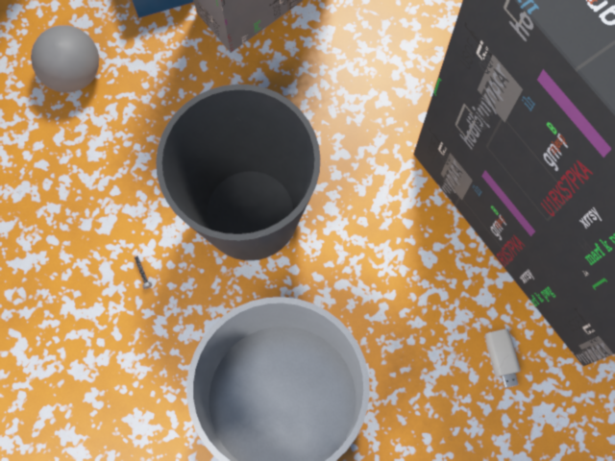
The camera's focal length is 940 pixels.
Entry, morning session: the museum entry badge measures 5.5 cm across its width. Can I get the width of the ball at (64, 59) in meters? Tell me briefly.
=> I'd estimate 0.038 metres.
